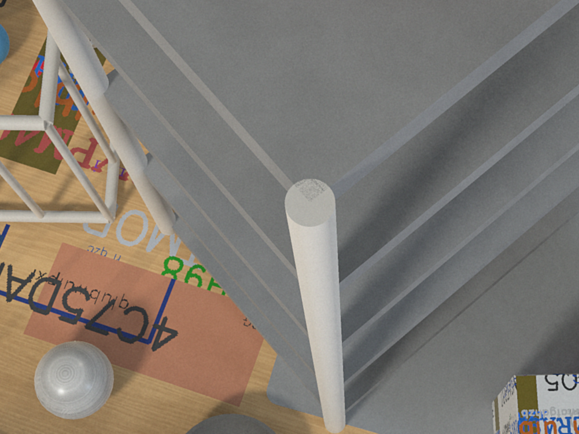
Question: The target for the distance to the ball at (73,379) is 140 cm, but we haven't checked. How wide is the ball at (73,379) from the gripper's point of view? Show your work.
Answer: Distance from the camera ≈ 84.2 cm
Edges: (45, 408), (101, 351)
Size in the image = √((101 − 45)² + (408 − 351)²) = 80 px
Focal length ≈ 1170 px
Physical size = distance from the camera × size in the image / focal length = 84.2 × 80 / 1170 = 5.8 cm
